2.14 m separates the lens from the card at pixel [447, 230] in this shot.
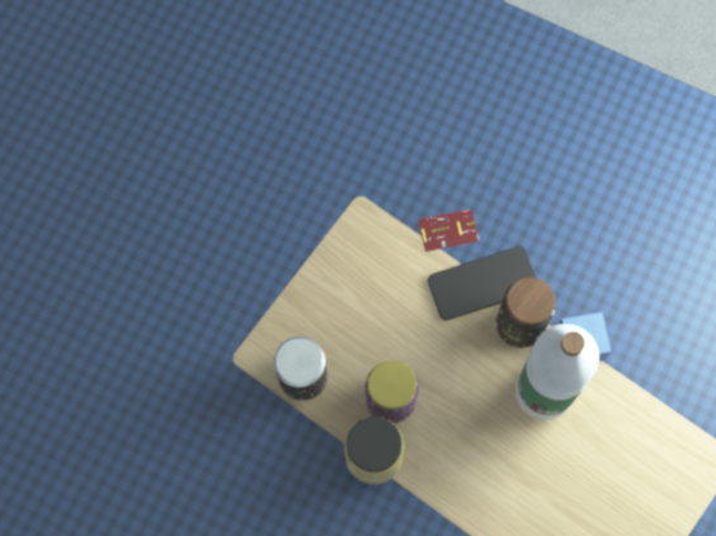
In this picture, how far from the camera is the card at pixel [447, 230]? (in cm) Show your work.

Distance from the camera = 214.0 cm (given)
There's nothing to calculate: the depth is 214.0 cm.
